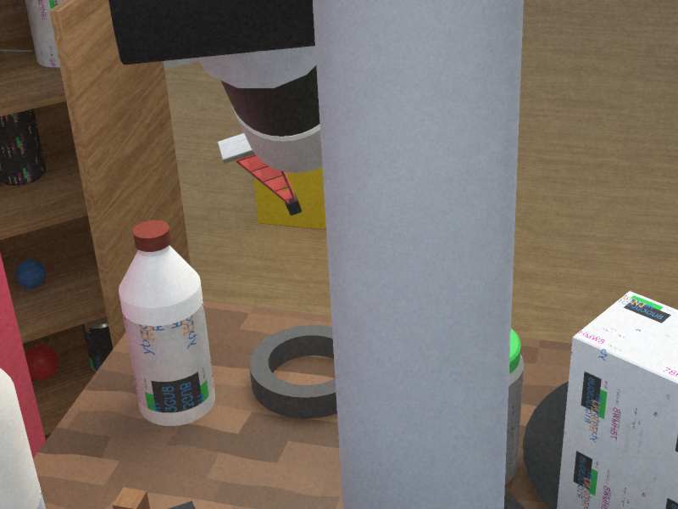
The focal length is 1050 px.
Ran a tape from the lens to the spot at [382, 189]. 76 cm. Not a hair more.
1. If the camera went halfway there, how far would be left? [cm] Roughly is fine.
38 cm
